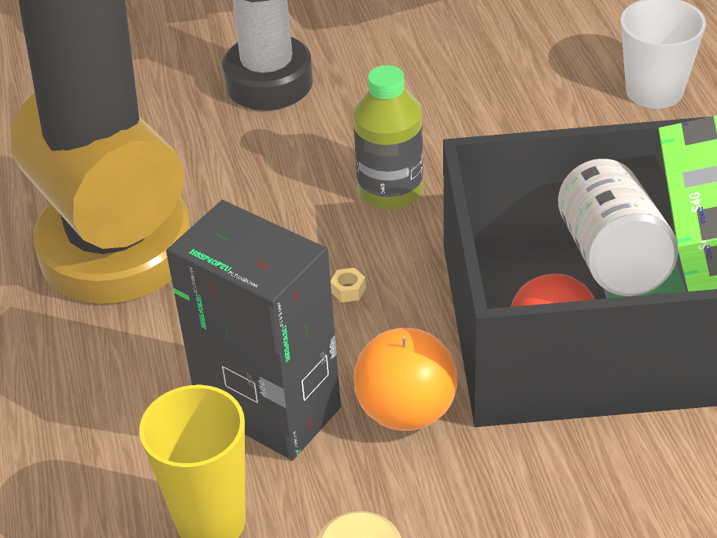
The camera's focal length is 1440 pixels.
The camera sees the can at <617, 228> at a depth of 1041 mm.
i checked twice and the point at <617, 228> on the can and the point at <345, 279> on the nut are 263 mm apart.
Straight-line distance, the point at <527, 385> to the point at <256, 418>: 203 mm.
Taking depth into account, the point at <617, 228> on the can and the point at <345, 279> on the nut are 263 mm apart.
